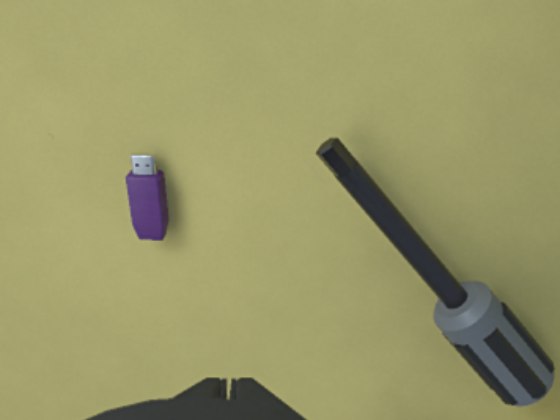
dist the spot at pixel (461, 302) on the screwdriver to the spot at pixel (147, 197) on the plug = 10.9 cm.
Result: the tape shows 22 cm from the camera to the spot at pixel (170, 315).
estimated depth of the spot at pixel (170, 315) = 22 cm.
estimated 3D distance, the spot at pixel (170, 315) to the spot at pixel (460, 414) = 12.5 cm.
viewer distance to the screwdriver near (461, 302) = 18.1 cm.
